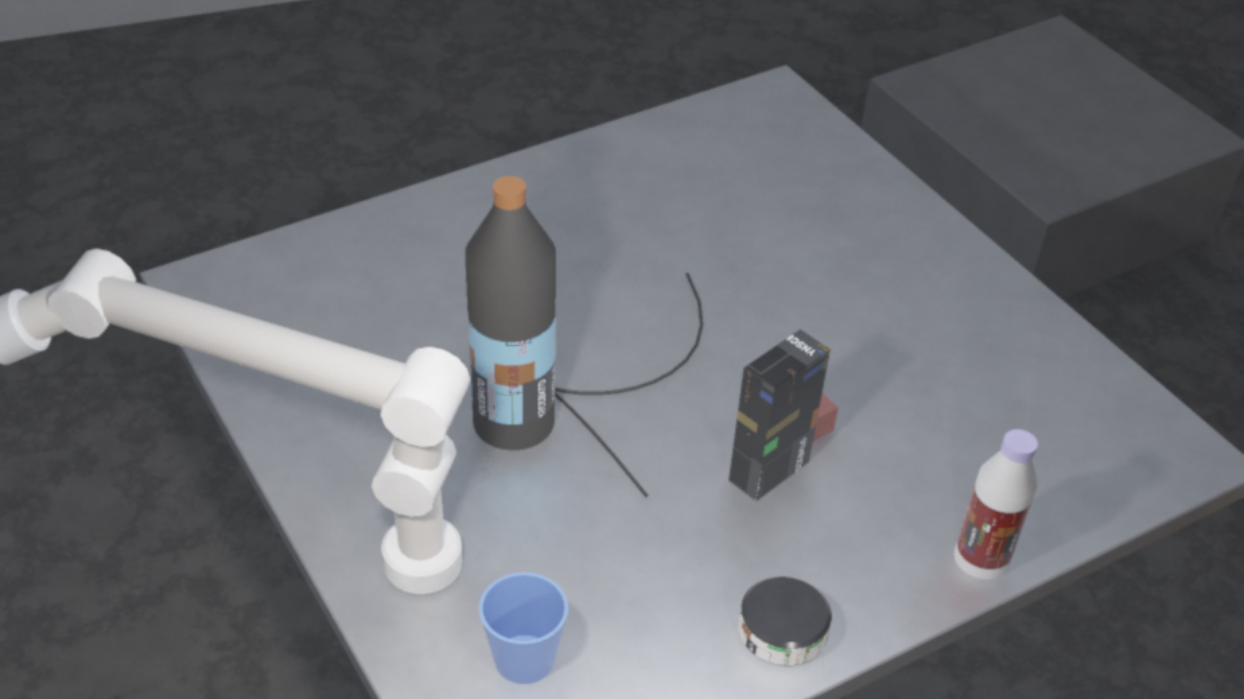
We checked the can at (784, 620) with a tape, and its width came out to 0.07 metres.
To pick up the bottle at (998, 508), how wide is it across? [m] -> Approximately 0.04 metres
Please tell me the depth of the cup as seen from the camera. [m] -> Approximately 1.17 metres
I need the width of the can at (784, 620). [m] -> 0.07 metres
